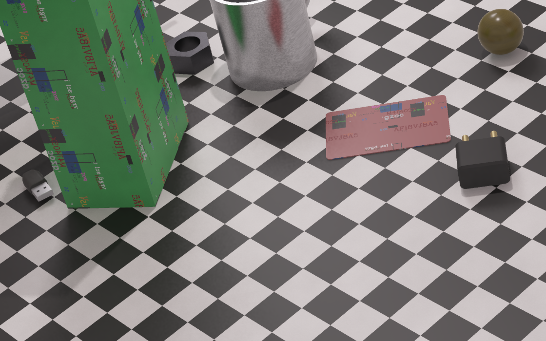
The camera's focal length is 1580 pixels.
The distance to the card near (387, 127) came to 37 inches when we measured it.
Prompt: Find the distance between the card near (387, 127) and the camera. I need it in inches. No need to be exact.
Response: 37 inches

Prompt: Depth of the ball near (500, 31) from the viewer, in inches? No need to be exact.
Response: About 38 inches

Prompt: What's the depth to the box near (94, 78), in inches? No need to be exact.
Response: About 34 inches

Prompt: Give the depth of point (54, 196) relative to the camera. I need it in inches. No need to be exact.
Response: About 38 inches

